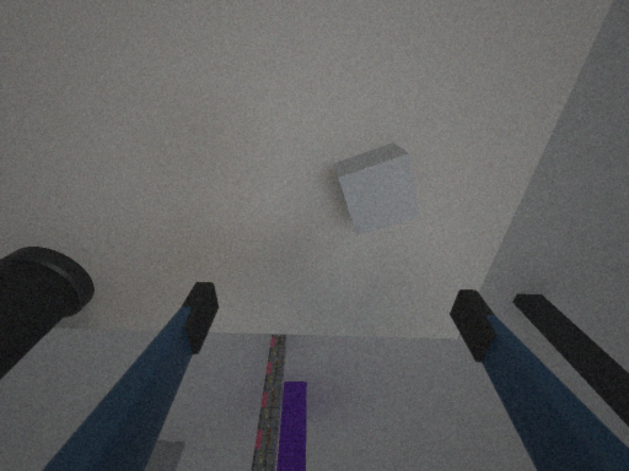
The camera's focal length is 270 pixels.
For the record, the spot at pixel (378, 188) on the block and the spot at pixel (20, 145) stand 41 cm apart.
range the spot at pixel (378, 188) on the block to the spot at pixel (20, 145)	41 cm
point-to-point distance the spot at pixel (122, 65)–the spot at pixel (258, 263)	27 cm
